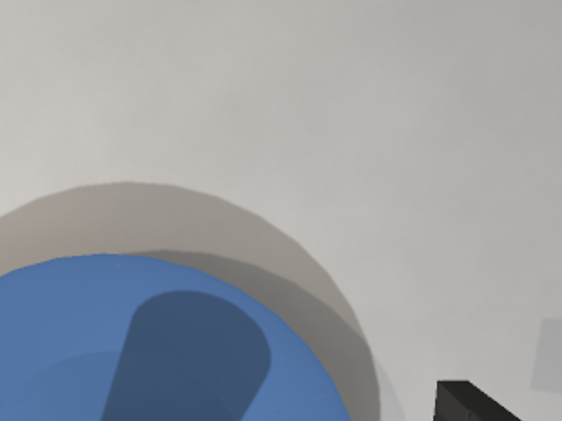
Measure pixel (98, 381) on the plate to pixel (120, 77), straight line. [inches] 5.1 inches
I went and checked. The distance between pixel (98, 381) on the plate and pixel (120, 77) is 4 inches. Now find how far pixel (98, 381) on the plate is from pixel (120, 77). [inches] 4 inches
